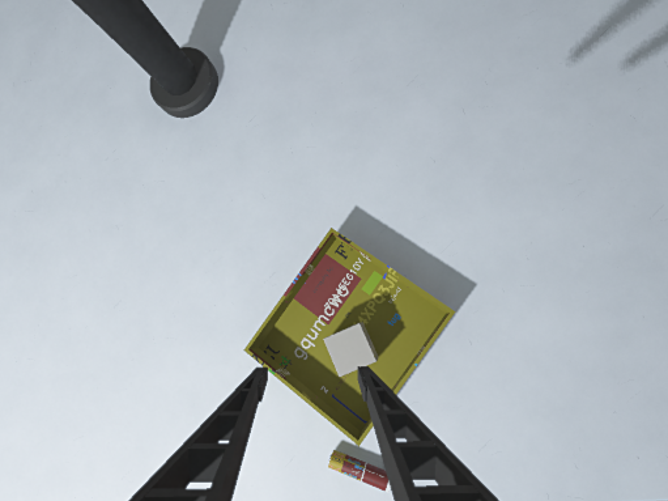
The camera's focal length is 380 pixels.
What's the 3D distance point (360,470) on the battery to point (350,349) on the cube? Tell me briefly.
Straight line: 124 mm.
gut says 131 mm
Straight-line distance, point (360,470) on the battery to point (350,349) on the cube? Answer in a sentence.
The distance is about 124 mm.
